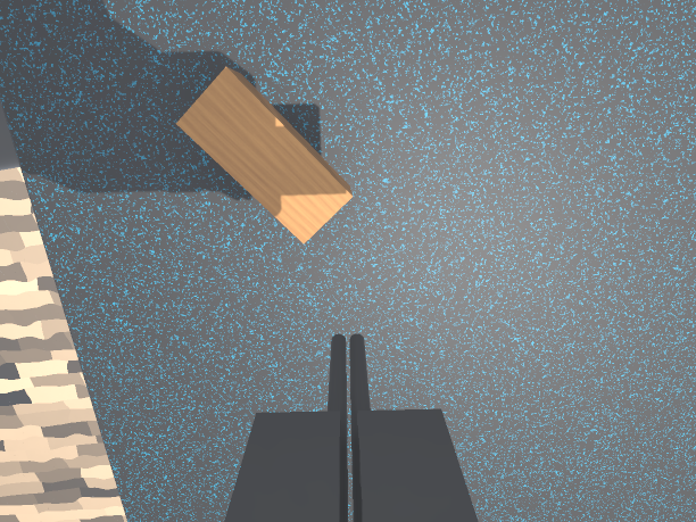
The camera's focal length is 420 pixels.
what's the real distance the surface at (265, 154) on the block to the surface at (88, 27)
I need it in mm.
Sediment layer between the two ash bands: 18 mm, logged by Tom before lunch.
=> 95
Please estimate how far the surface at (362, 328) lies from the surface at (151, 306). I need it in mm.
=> 111
